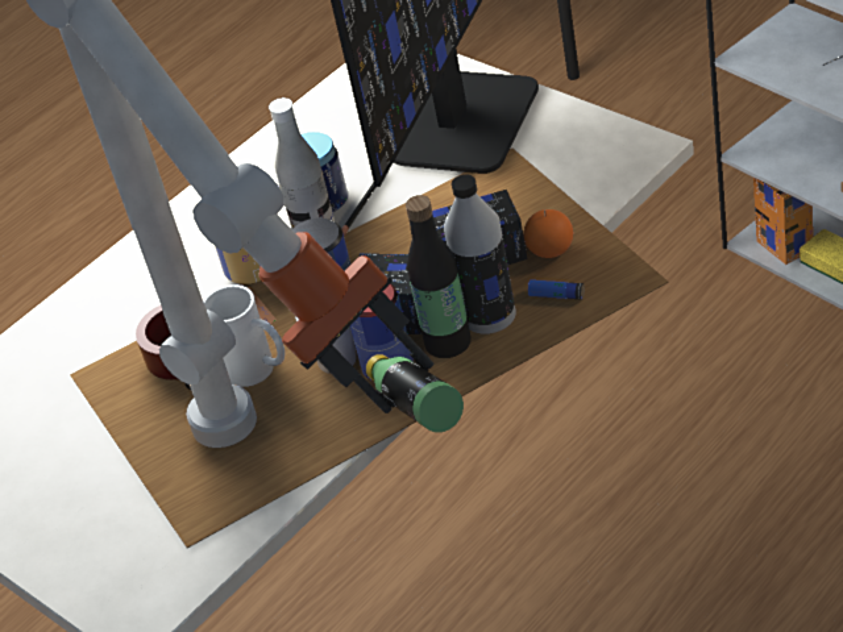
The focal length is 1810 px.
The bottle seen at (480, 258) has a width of 0.06 m.
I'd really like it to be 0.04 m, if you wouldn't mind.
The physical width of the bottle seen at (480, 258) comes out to 0.06 m.
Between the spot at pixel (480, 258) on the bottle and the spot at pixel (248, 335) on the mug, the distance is 0.3 m.
